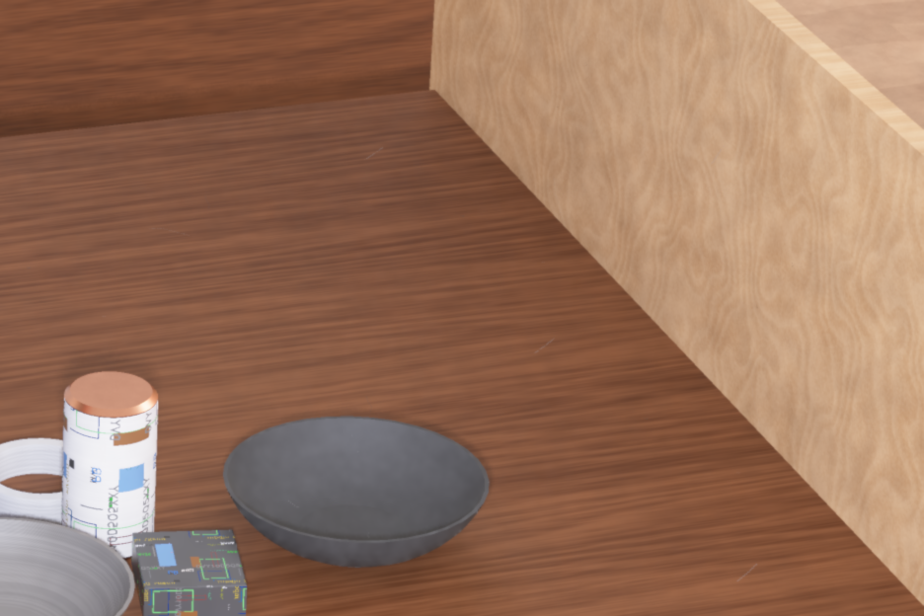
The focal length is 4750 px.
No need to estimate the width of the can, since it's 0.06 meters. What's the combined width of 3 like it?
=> 0.18 meters.
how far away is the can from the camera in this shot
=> 3.09 meters.
